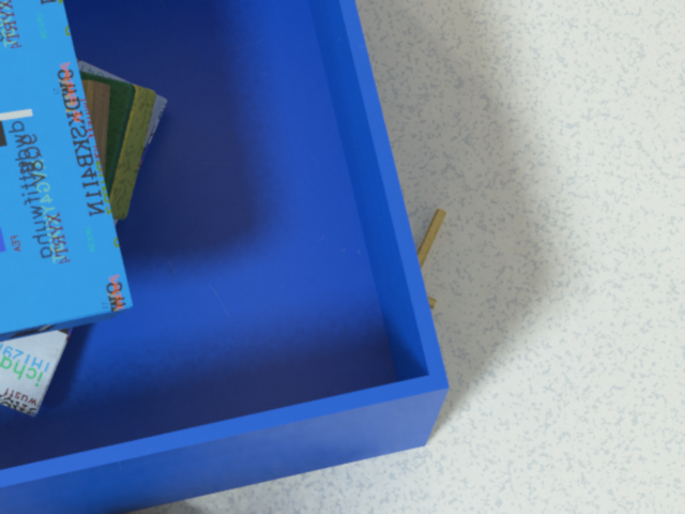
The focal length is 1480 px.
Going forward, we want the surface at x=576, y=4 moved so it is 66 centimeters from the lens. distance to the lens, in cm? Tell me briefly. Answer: 78 centimeters or so.
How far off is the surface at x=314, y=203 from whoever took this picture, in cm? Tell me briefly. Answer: I'd say 75 centimeters.
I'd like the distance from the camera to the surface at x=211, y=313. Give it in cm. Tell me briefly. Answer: Depth: 73 centimeters.
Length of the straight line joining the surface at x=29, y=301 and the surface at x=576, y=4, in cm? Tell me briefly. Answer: Just about 35 centimeters.
